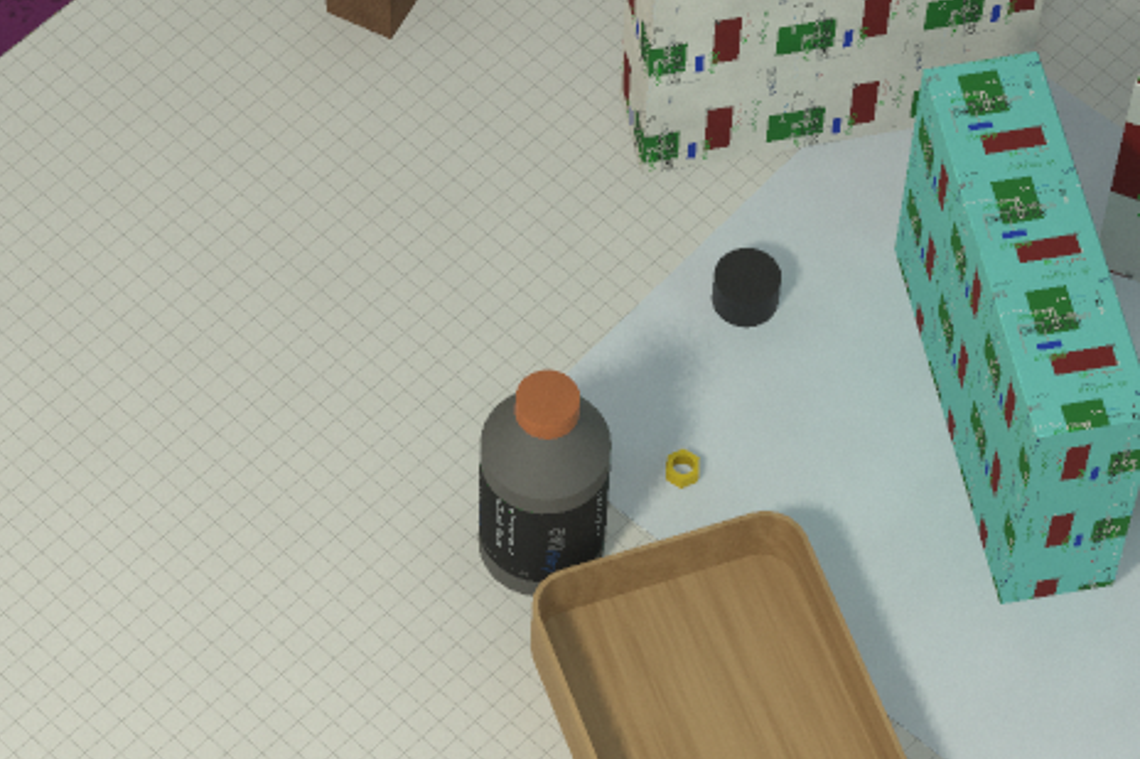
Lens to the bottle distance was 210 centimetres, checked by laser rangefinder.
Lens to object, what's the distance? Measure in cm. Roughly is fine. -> 210 centimetres
